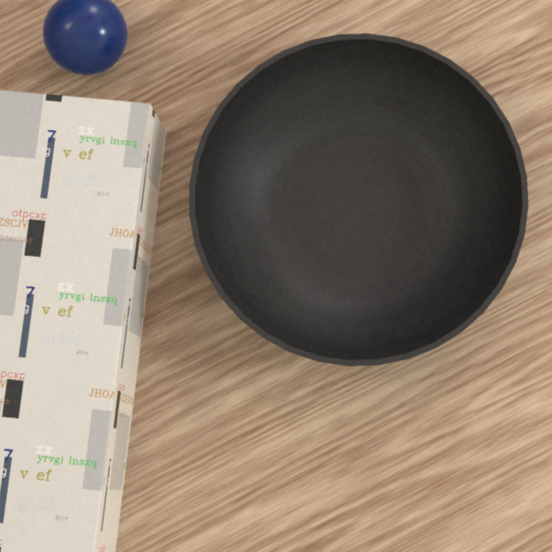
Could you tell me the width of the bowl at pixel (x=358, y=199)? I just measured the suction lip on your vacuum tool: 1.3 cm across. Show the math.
Distance ≈ 67.6 cm
Edges: (189, 199), (527, 199)
Span in pixels = 527 − 189 = 338 px
Focal length ≈ 1360 px
Actual span = distance × span in pixels / focal length = 67.6 × 338 / 1360 = 16.8 cm
